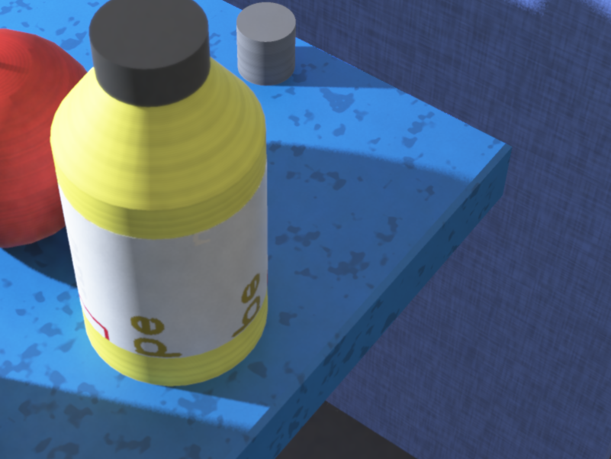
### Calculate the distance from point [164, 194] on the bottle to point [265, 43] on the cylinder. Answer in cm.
14.6

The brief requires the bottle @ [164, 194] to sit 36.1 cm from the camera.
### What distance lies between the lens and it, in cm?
33.6

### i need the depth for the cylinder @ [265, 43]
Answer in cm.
46.9

